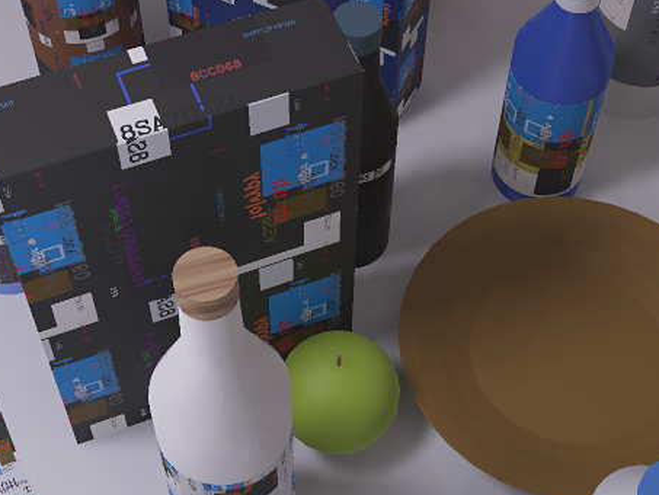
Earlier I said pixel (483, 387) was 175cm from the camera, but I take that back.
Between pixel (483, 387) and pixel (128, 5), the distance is 39cm.
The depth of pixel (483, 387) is 89cm.
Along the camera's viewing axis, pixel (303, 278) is 81cm out.
